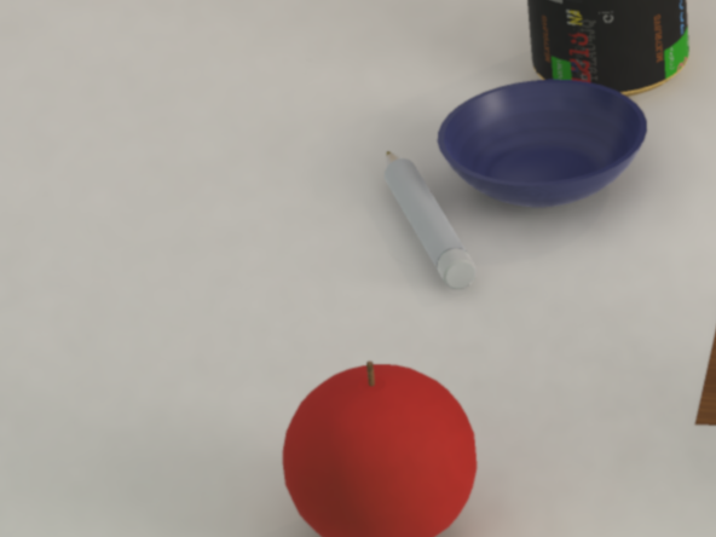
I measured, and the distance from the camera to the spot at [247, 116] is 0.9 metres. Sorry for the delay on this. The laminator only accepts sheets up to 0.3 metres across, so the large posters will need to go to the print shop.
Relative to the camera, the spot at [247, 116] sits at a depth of 0.9 metres.
